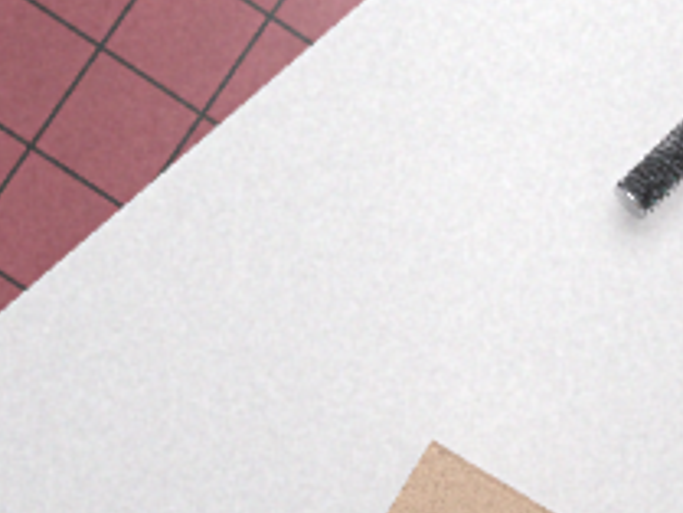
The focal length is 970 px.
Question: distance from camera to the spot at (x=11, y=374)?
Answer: About 17.3 in.

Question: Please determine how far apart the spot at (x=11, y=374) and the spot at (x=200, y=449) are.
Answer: About 3.3 in.

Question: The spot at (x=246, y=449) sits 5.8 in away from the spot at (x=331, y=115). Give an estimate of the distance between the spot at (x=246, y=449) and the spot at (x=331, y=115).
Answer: 5.8 in.

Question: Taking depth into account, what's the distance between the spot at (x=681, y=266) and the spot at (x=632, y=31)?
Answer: About 4.1 in.

